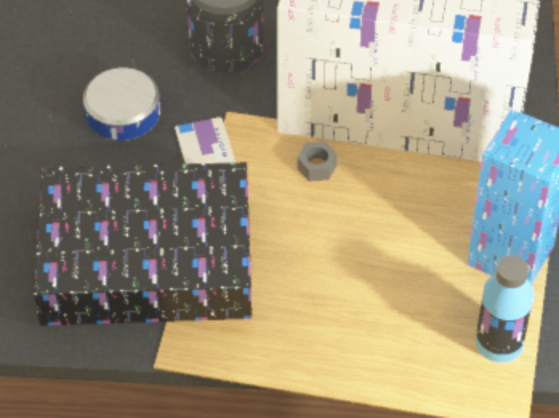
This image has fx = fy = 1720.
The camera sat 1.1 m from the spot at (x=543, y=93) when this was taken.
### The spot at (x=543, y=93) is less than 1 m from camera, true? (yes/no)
no

